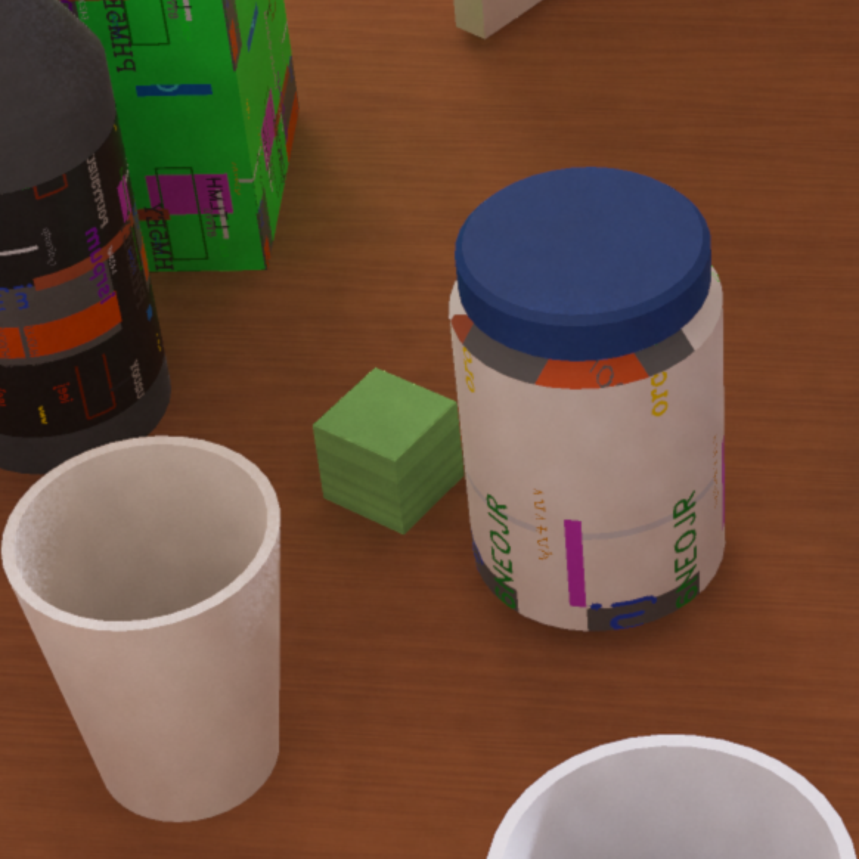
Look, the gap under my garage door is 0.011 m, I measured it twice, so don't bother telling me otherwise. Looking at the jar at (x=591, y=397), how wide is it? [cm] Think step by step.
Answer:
Distance from the camera ≈ 66.7 cm
Endpoints: (457, 400), (721, 397)
Apparent size = √((721 - 457)² + (400 - 397)²) = 264 px
Focal length ≈ 2580 px
Real size = distance from the camera · apparent size / focal length = 66.7 · 264 / 2580 = 6.8 cm
